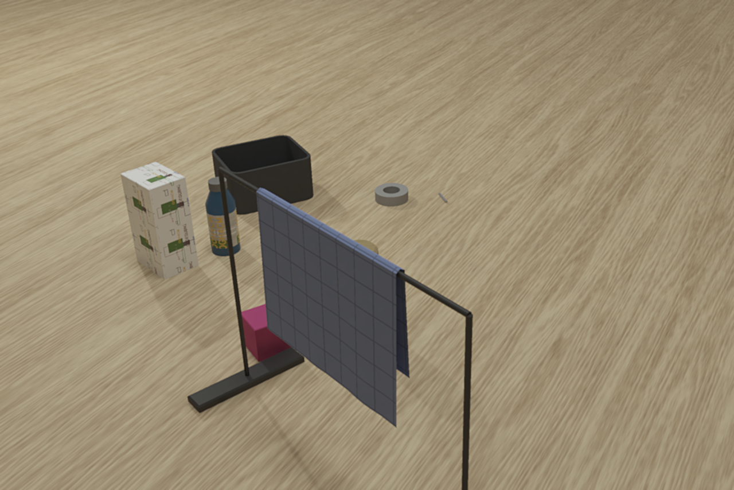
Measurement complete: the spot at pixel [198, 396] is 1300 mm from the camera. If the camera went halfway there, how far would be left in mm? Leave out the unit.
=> 650
